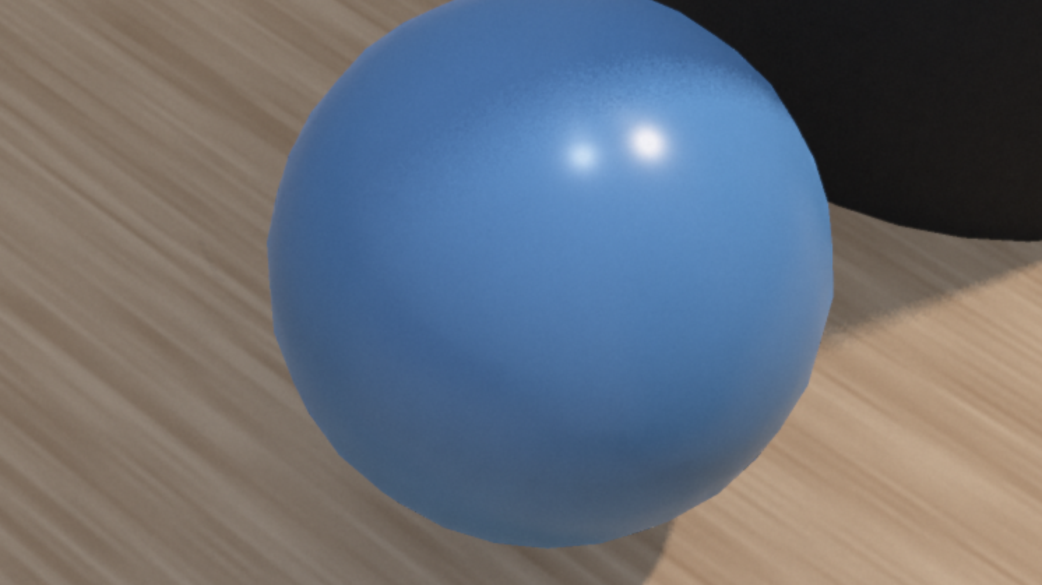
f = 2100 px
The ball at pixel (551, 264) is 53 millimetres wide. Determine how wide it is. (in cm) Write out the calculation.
Real span ~ 5.3 cm (given)
So the width is 5.3 cm.
